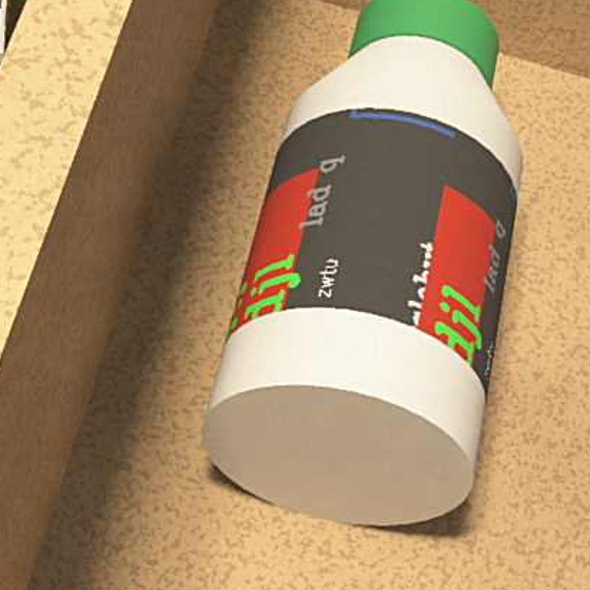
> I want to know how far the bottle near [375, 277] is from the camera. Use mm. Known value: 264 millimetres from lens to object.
264 millimetres.
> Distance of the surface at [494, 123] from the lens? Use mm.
292 millimetres.
